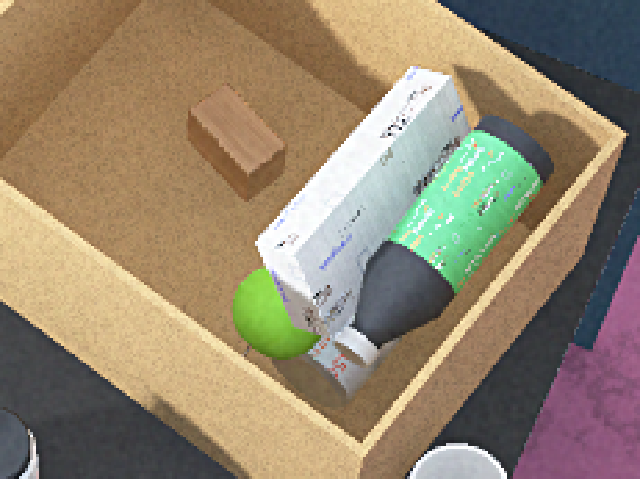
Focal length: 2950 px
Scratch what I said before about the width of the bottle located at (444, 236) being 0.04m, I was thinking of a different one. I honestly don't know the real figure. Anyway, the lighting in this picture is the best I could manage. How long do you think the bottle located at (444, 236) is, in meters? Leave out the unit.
0.2

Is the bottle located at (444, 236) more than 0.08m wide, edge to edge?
No

